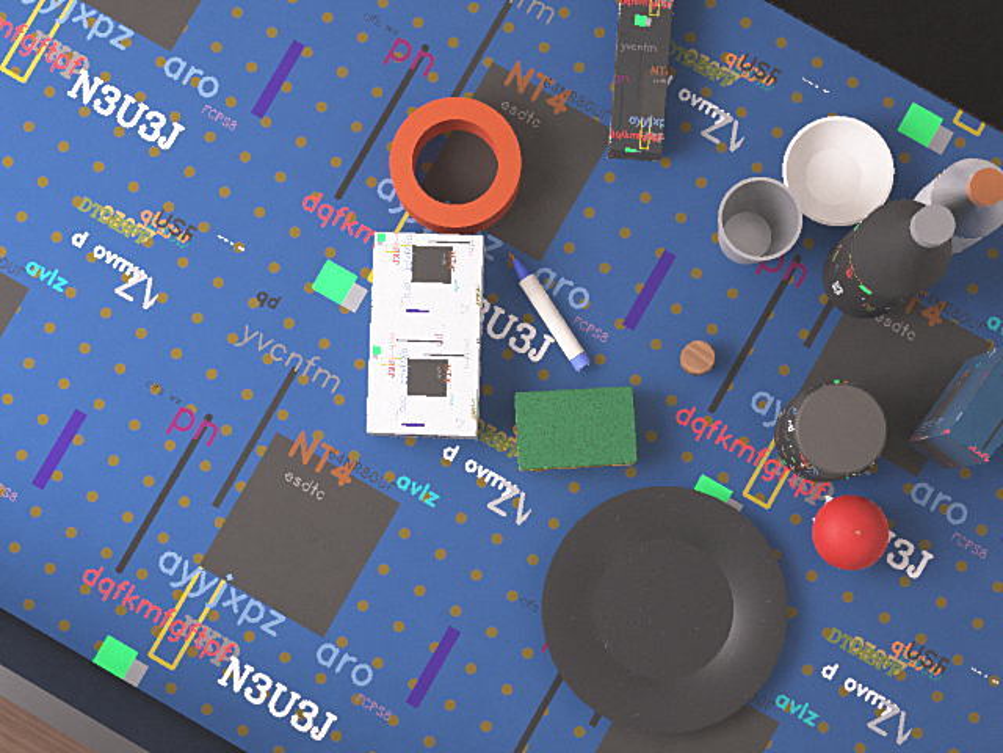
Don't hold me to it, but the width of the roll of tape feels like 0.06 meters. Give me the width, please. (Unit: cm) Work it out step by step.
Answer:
Distance ≈ 173.3 cm
Edges: (391, 166), (519, 166)
Apparent span = 519 - 391 = 128 px
Focal length ≈ 1990 px
Physical span = distance × apparent span / focal length = 173.3 × 128 / 1990 = 11.1 cm
